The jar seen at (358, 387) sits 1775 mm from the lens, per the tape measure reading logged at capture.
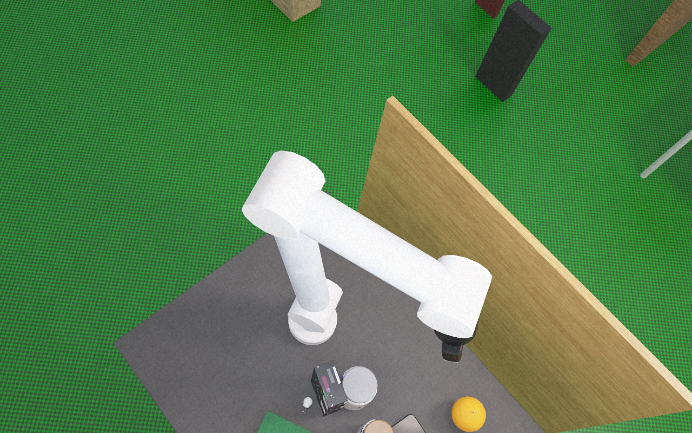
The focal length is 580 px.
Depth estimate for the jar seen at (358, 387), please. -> That's given as 1775 mm.
